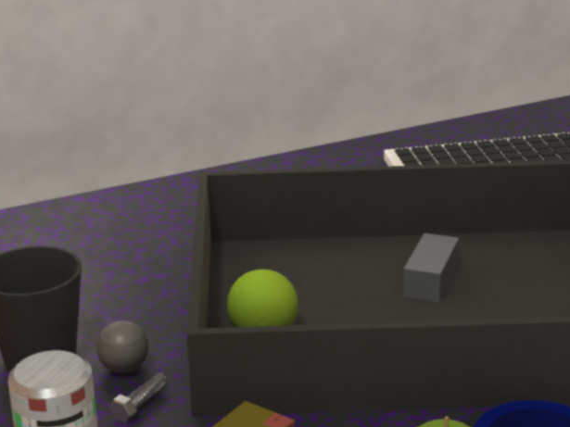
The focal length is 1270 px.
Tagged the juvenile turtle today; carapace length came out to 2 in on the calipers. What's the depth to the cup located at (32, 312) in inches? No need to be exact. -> 39
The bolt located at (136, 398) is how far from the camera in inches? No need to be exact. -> 39
